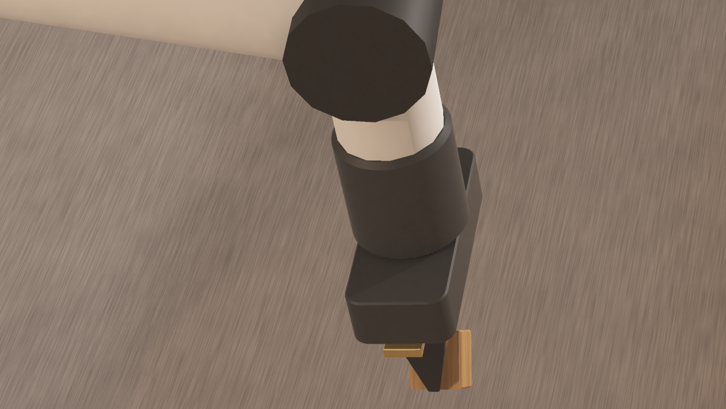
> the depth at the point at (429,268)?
1.281 m
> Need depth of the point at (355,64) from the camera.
1.195 m
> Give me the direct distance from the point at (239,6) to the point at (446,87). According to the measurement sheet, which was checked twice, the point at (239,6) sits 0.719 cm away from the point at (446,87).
That 0.719 cm doesn't fit this picture. I'd estimate 0.719 m.
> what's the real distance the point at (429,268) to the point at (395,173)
0.061 m
